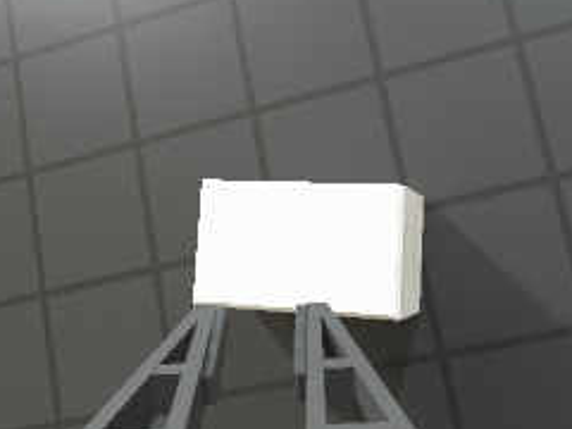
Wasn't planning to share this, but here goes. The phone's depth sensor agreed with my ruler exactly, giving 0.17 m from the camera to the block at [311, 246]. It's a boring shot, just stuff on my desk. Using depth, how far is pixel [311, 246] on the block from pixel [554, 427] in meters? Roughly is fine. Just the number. 0.08
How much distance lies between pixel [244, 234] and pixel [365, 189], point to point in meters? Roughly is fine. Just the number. 0.03
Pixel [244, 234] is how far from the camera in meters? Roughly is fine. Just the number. 0.18
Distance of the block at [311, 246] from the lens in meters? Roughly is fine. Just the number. 0.17
